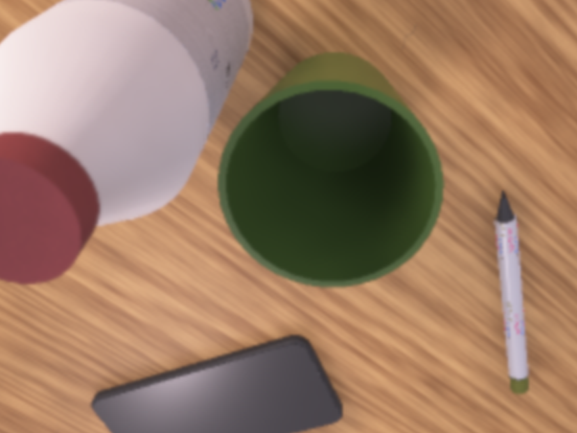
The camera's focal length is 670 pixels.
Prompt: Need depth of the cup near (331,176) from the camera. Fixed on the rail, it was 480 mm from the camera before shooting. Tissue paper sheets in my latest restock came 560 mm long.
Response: 480 mm

